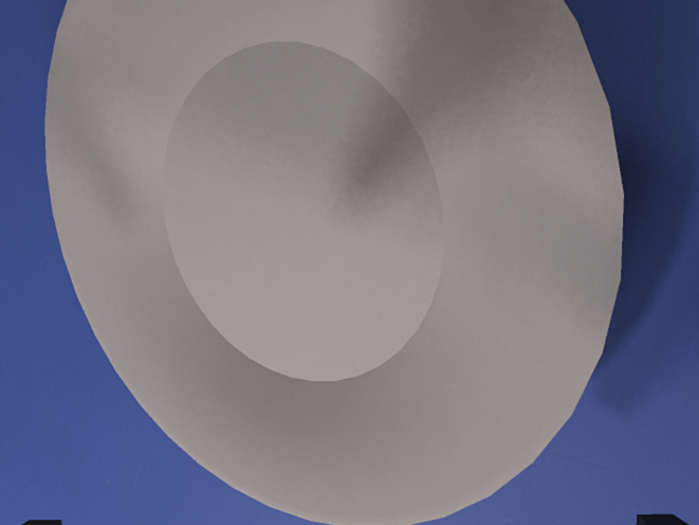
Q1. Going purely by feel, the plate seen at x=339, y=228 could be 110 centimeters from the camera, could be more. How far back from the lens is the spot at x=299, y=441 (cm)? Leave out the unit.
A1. 13.2

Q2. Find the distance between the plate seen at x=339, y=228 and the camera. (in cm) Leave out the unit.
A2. 11.8

